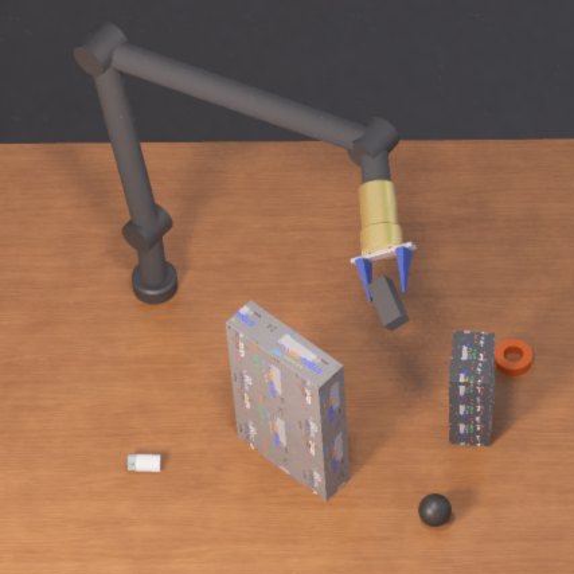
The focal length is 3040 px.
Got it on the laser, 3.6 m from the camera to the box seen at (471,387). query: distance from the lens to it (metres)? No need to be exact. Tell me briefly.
You said it's 3.6 m.

